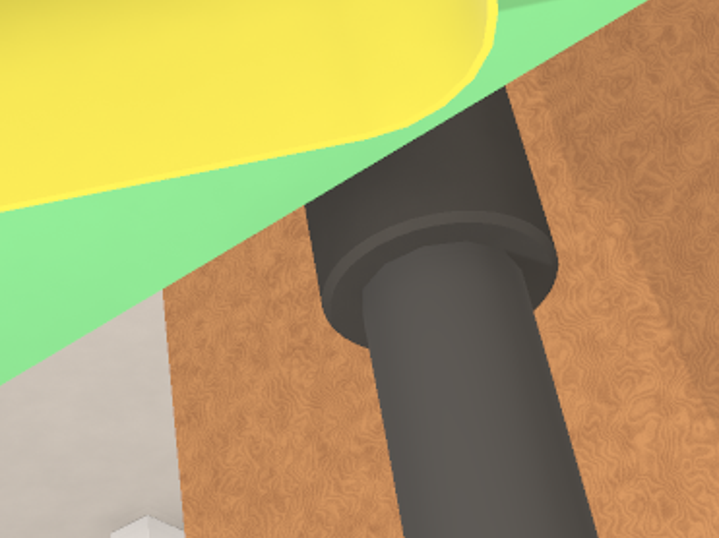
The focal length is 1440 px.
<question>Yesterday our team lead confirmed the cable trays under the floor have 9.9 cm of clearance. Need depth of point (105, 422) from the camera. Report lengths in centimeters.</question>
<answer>206.6 cm</answer>
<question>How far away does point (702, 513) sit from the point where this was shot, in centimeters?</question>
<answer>65.2 cm</answer>
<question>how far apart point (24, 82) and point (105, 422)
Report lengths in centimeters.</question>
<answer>172.5 cm</answer>
